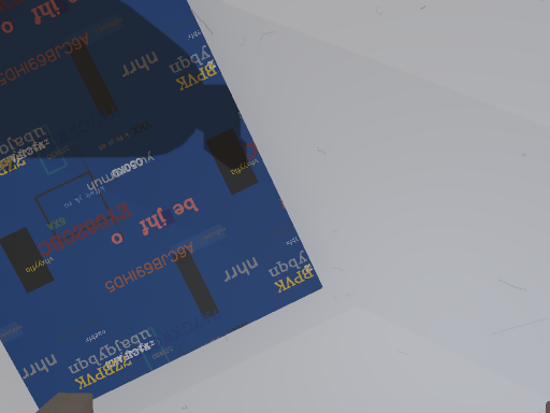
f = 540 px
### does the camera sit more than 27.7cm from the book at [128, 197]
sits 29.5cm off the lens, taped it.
yes

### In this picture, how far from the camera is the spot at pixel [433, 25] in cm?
31.6

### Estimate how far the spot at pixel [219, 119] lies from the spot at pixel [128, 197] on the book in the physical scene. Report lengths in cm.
6.6

